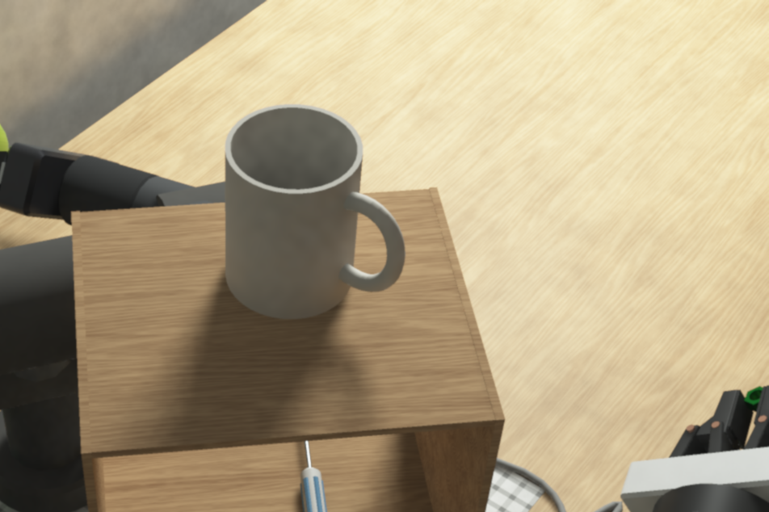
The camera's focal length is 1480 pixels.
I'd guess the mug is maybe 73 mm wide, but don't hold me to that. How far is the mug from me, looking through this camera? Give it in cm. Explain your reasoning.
Physical size ≈ 9.0 cm
Edge pixels: (226, 212), (388, 210)
Size in the image = sqrt((388 - 226)^2 + (212 - 210)^2) = 162 px
Distance from the camera = focal length * physical size / size in the image = 1480 * 9.0 / 162 = 82.2 cm
